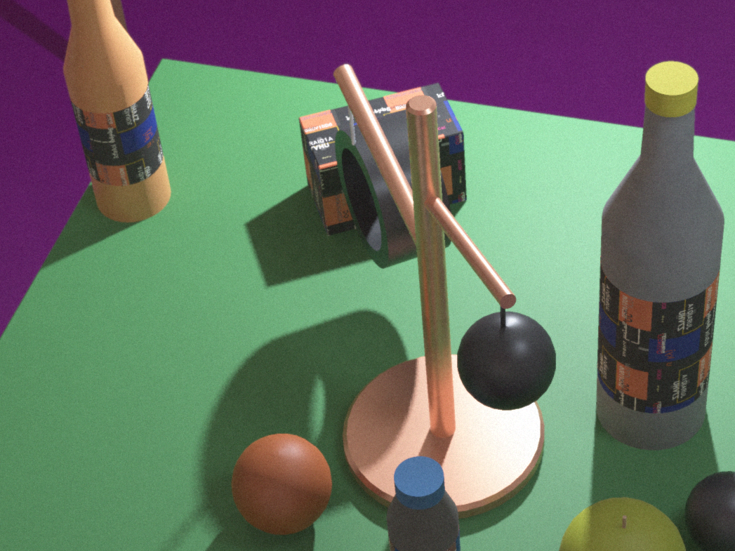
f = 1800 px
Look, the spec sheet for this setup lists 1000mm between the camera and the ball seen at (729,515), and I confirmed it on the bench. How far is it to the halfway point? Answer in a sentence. Going by the figure you gave, it's 500mm.
